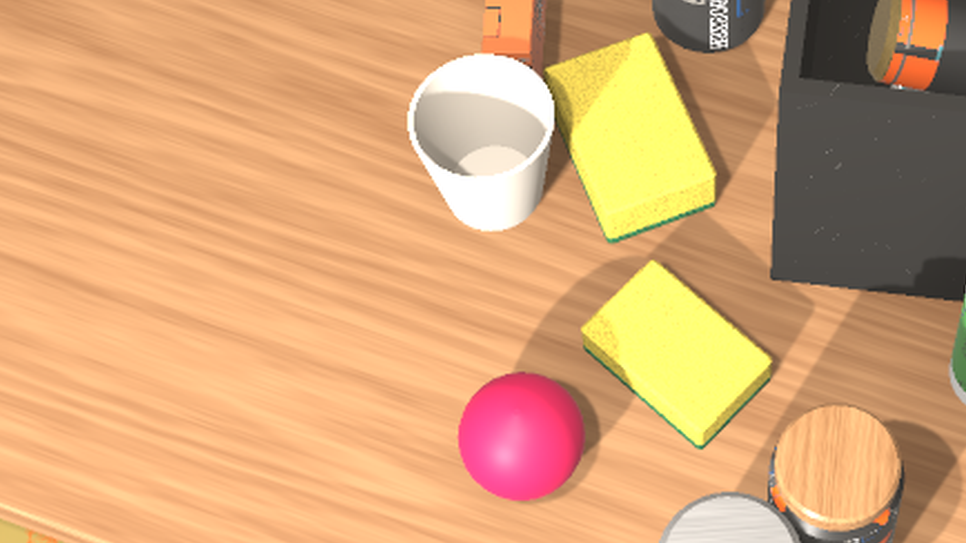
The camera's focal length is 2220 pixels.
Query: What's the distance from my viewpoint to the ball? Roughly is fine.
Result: about 118 cm
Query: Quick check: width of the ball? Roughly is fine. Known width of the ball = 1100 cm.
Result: That 1100 cm doesn't fit this picture. I'd estimate 7 cm.
